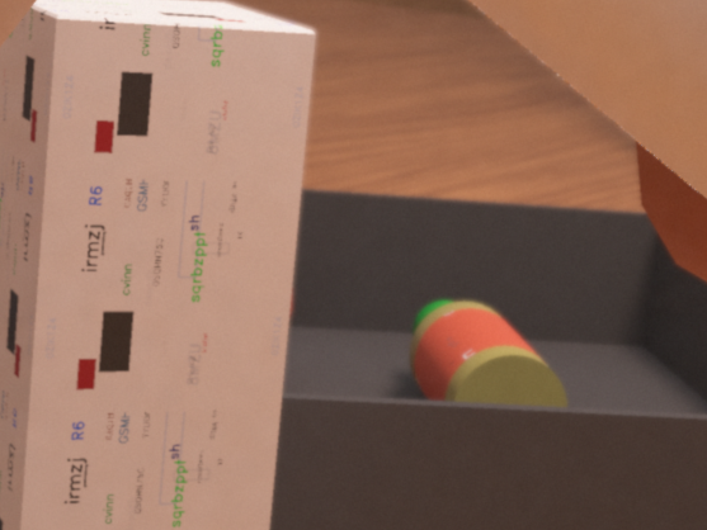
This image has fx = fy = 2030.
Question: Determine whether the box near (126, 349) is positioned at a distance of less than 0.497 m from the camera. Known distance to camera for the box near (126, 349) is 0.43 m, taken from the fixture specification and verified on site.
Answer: yep

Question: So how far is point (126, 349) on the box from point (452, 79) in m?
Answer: approximately 1.484 m

